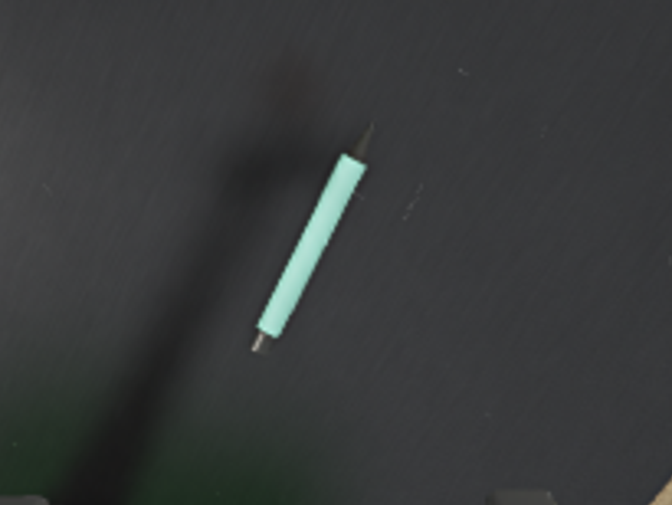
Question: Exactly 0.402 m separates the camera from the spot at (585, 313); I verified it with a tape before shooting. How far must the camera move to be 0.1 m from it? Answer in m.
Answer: 0.302

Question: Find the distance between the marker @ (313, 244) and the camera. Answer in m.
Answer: 0.369

